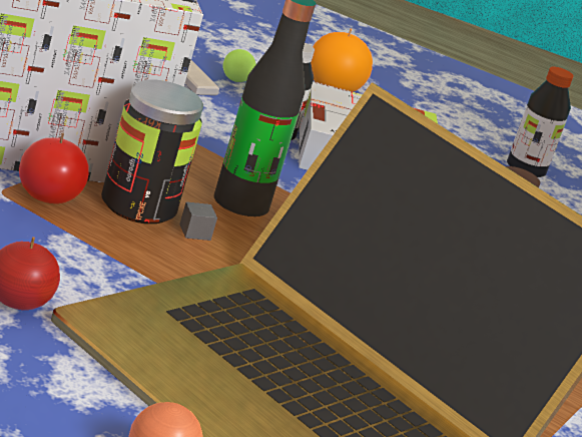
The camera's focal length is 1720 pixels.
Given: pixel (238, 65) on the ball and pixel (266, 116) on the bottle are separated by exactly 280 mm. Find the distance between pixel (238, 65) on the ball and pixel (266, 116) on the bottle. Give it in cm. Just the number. 28
